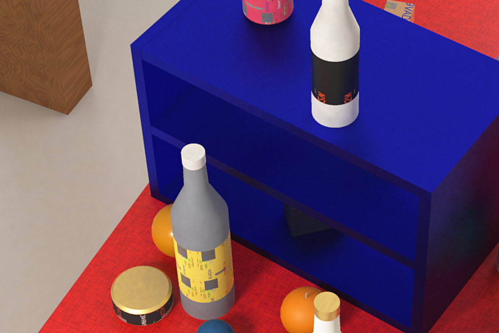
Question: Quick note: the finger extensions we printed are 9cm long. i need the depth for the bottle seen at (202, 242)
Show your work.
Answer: Real span ≈ 7.5 cm
Edge pixels: (173, 235), (229, 228)
Span in pixels = sqrt((229 - 173)^2 + (235 - 228)^2) = 56 px
Focal length ≈ 1490 px
Distance from the camera = focal length * real span / span in pixels = 1490 * 7.5 / 56 = 199.6 cm
